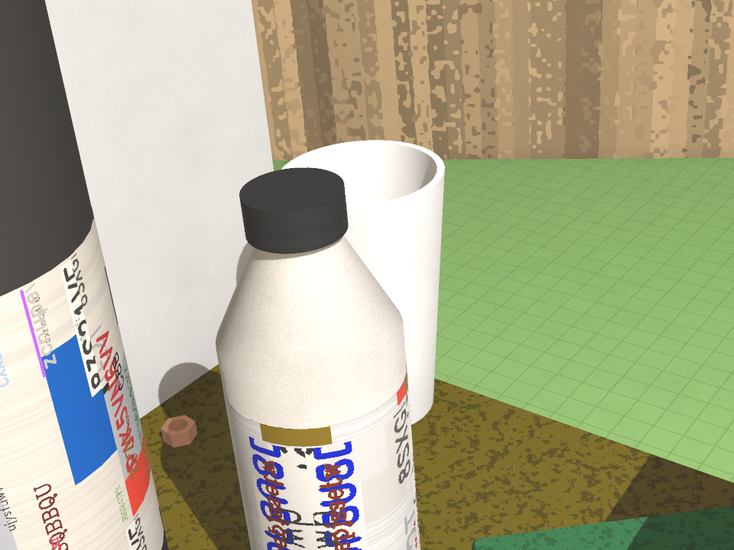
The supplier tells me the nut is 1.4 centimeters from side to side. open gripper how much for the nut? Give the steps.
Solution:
Actual span = 1.4 cm, as given
No estimate is needed, so the answer is 1.4 cm.
